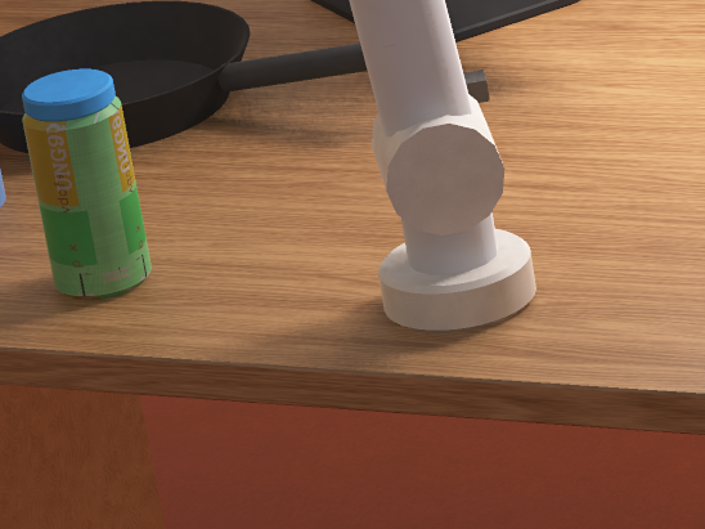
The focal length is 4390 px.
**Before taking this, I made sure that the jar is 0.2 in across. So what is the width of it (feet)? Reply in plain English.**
0.2 in can't be right. It looks like about 0.2 feet.

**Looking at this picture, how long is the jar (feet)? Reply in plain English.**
0.5 feet, roughly.

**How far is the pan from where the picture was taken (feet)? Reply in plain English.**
About 11.7 feet from the camera.

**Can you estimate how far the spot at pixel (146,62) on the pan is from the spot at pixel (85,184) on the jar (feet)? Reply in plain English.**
Somewhere around 1.6 feet.

